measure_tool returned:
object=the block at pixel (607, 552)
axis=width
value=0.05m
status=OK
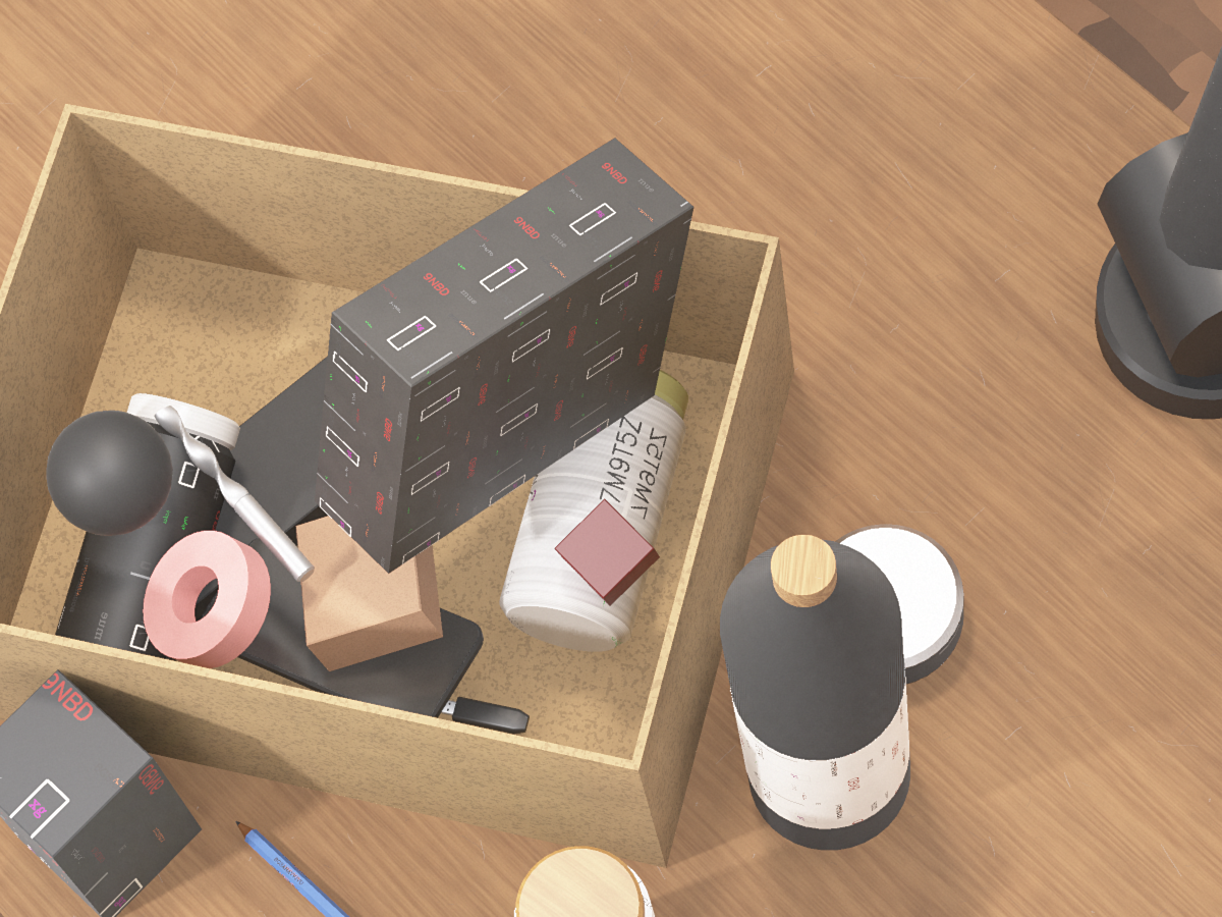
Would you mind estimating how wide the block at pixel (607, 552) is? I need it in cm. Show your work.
Physical size ≈ 5.0 cm (as stated)
Answer: 5.0 cm
